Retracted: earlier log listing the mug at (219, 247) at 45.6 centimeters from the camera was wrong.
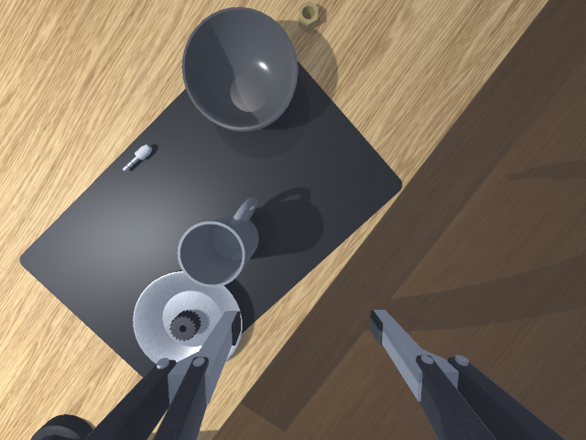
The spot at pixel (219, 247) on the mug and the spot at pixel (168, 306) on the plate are 12.3 centimeters apart.
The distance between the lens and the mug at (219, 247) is 33 centimeters.
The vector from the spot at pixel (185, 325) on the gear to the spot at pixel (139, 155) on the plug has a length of 25.4 centimeters.
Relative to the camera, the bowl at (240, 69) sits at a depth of 30.6 centimeters.
